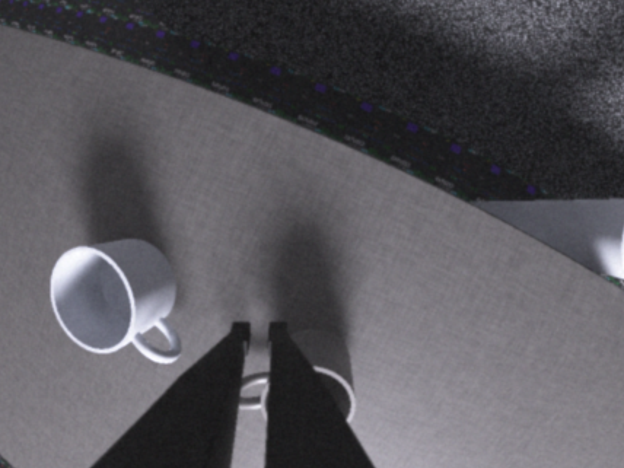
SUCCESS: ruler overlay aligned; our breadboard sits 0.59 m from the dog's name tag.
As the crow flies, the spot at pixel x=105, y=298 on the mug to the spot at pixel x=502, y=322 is 0.39 m.
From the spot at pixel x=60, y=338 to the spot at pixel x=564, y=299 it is 0.55 m.
